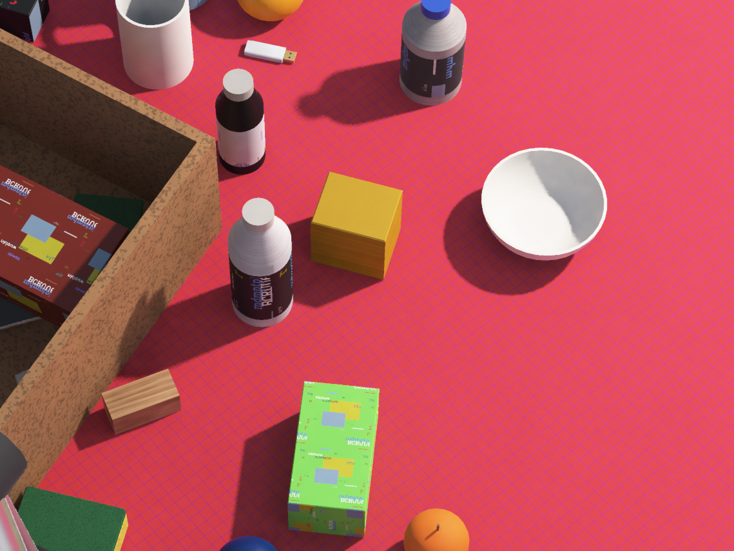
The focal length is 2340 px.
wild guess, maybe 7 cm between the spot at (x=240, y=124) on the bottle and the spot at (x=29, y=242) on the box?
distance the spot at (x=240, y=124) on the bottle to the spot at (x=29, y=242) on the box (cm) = 25
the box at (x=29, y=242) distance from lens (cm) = 223
